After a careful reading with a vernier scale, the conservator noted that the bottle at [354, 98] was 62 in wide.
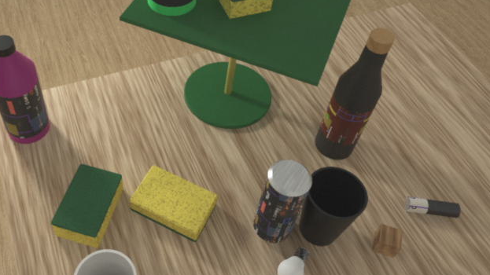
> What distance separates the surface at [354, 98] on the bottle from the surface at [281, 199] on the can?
~7.3 in
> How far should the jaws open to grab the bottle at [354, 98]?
It looks closer to 2.3 in, so I'd double-check that 62 in.
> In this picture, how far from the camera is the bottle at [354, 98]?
~27.1 in
